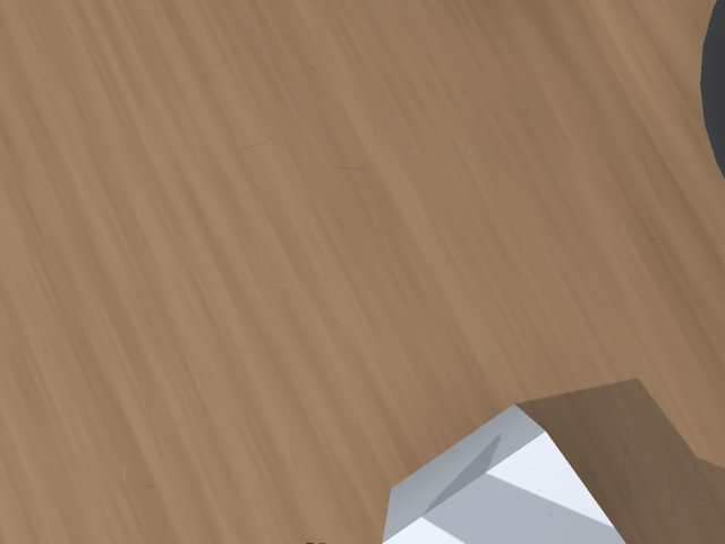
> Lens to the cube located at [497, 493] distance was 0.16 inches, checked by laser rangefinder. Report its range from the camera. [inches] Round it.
0.16 inches can't be right. It looks like about 6 inches.
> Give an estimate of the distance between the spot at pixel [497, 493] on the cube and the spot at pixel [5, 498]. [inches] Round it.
~7 inches
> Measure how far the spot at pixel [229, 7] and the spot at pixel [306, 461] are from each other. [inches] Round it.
~7 inches
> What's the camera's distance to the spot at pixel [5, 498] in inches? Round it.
~9 inches
